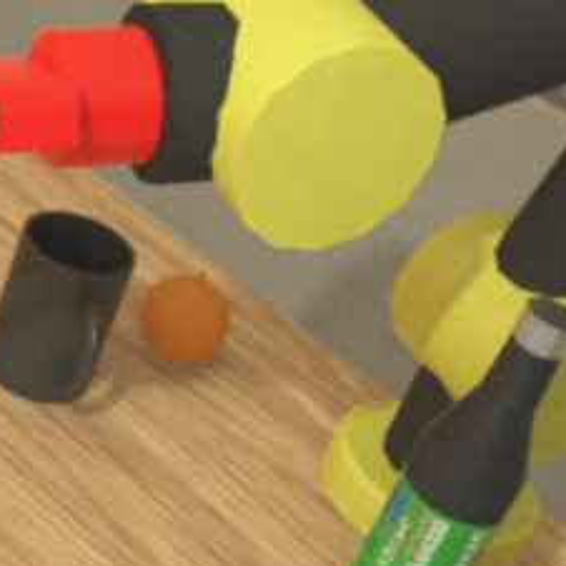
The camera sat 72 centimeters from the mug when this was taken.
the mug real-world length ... 9 centimeters
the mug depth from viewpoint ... 72 centimeters
